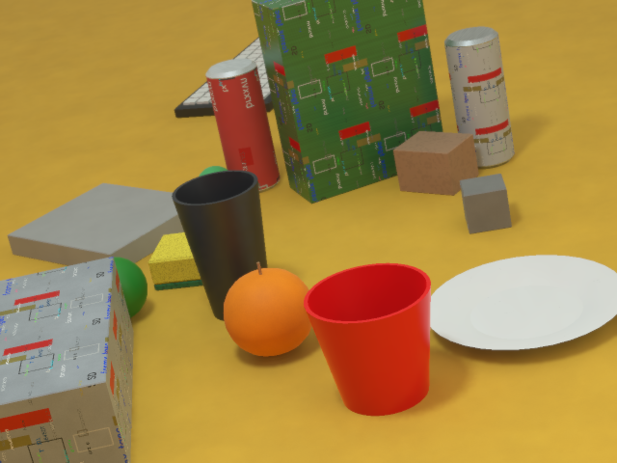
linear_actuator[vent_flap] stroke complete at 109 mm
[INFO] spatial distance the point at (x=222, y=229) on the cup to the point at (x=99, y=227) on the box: 277 mm
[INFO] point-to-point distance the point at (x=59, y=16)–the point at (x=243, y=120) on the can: 1101 mm
